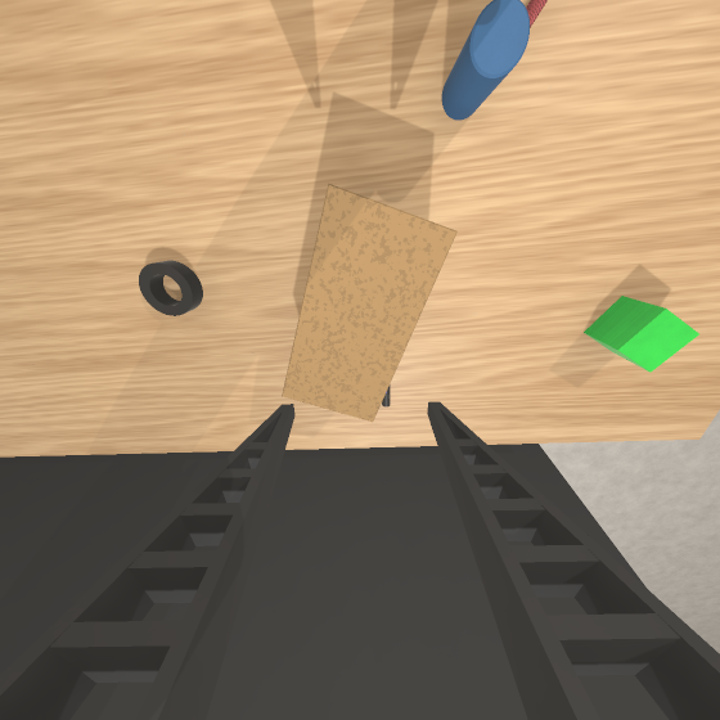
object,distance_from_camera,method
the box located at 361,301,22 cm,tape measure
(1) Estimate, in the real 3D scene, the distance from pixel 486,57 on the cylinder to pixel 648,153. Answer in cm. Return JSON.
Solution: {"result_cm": 21.7}
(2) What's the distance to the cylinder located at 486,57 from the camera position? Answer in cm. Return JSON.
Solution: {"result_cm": 17.6}
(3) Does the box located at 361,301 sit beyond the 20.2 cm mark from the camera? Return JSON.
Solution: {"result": true}
